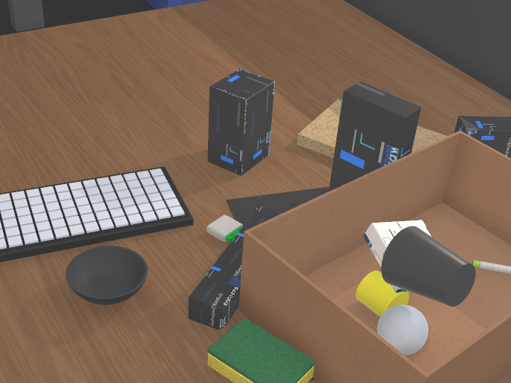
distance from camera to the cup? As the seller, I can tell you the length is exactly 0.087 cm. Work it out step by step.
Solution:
0.087 cm can't be right, so I'll go by the picture.
Physical span: about 9.8 cm
Edge pixels: (387, 247), (470, 289)
Apparent span = sqrt((470 - 387)^2 + (289 - 247)^2) = 93 px
Focal length: about 760 px
Distance = focal length * physical span / apparent span = 760 * 9.8 / 93 = 80.1 cm
